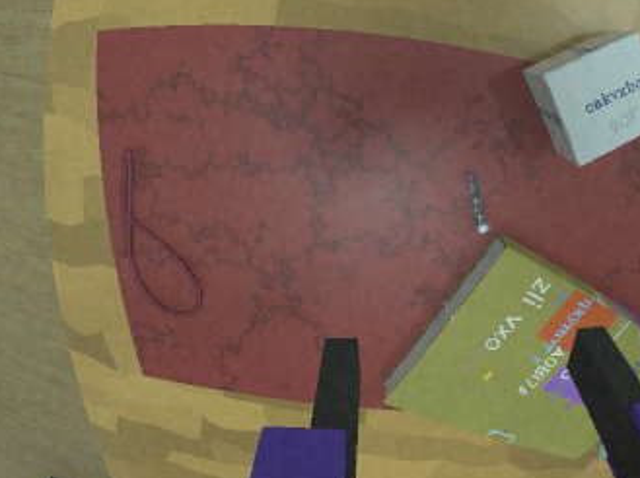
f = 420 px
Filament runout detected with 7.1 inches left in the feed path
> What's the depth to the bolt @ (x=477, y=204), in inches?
8.9 inches
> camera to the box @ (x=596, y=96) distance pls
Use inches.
6.5 inches
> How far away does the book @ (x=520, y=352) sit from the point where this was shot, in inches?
9.9 inches
